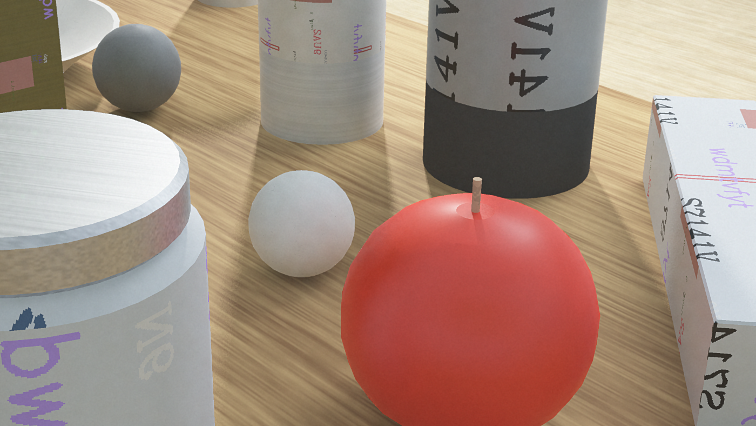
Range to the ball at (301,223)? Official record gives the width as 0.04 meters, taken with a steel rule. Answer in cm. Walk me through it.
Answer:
Real span ≈ 4.0 cm (from the question)
Edges: (248, 223), (354, 223)
Span in the image = 354 - 248 = 106 px
Focal length ≈ 1230 px
Distance = focal length · real span / span in the image = 1230 · 4.0 / 106 = 46.4 cm
